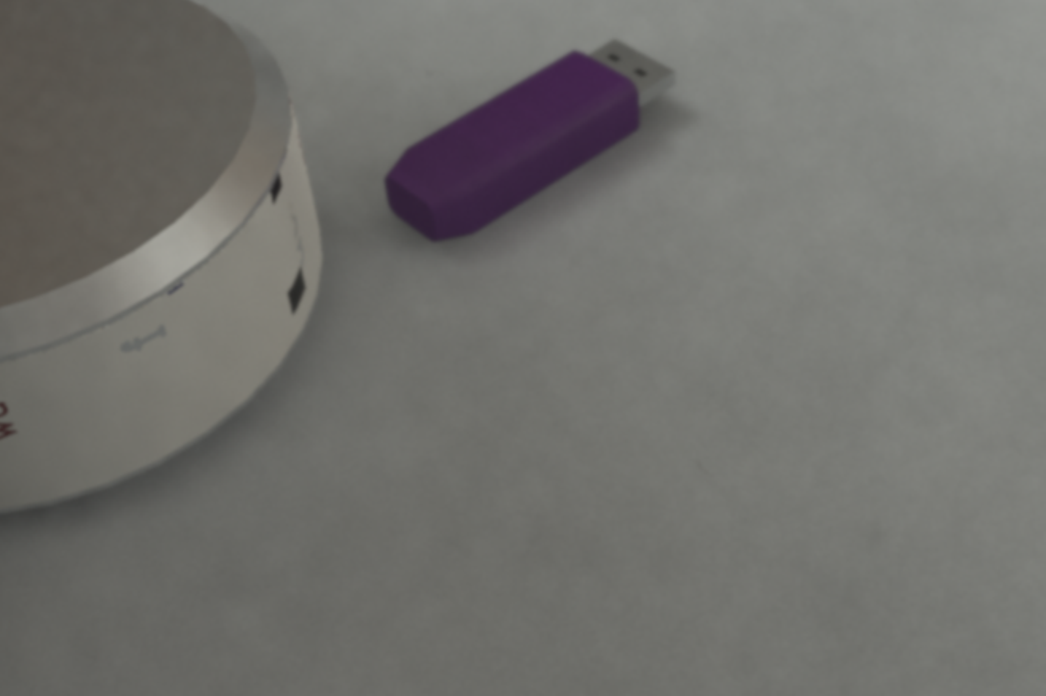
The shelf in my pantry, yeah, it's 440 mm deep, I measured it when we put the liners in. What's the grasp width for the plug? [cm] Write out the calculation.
Distance ≈ 24.7 cm
Opposite edges: (502, 90), (556, 180)
Size in pixels = sqrt((556 - 502)^2 + (180 - 90)^2) = 105 px
Focal length ≈ 1580 px
Physical size = distance * size in pixels / focal length = 24.7 * 105 / 1580 = 1.6 cm
